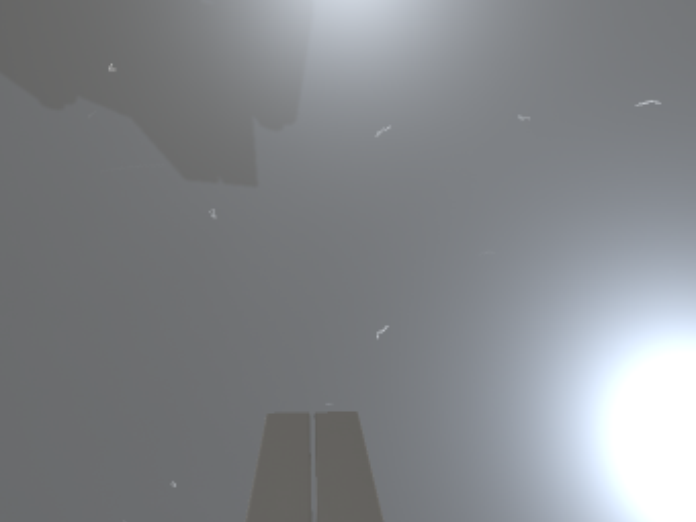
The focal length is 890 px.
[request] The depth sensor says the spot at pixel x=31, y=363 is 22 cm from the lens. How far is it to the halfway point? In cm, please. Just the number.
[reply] 11
